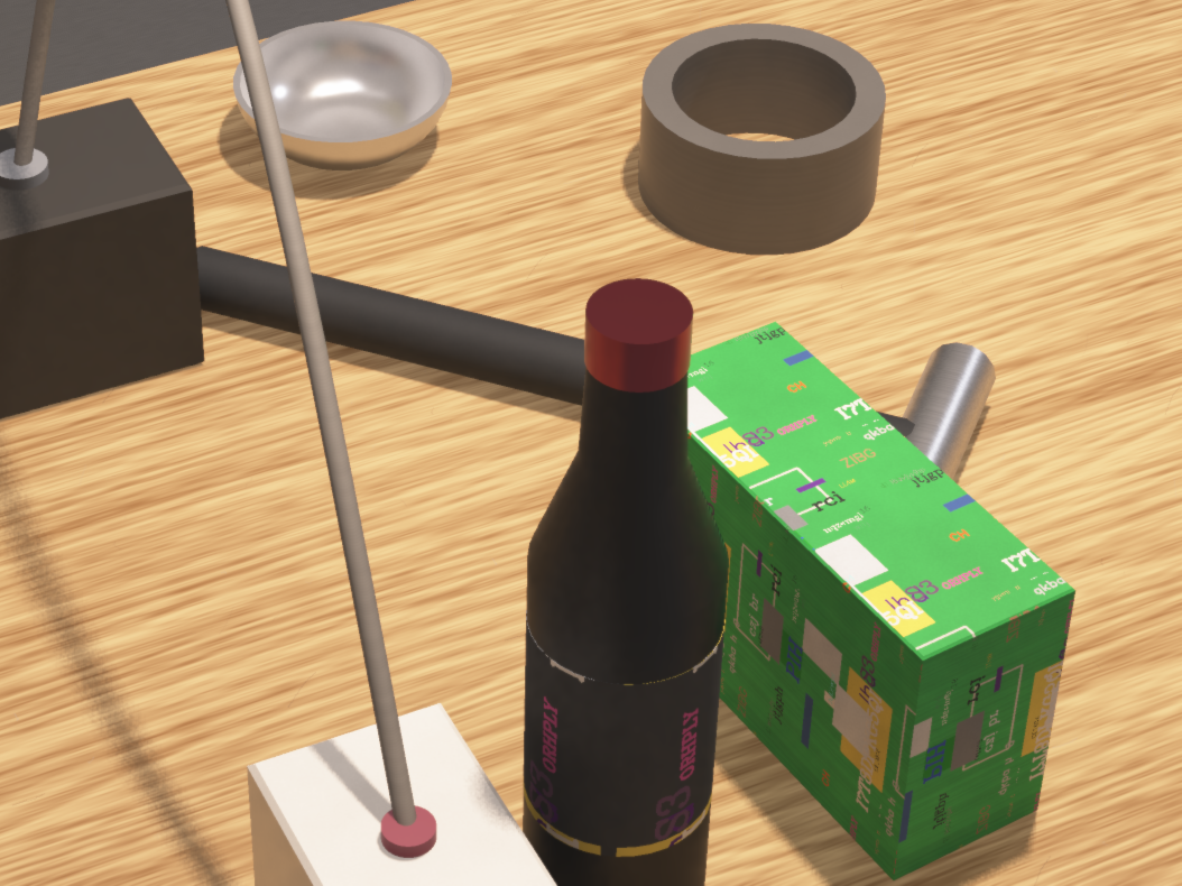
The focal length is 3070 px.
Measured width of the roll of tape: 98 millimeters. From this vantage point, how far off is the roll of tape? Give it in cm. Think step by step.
True size ~ 9.8 cm (given)
Edge pixels: (640, 132), (881, 146)
Size in pixels = sqrt((881 - 640)**2 + (146 - 132)**2) = 241 px
Depth = focal length * true size / size in pixels = 3070 * 9.8 / 241 = 124.8 cm
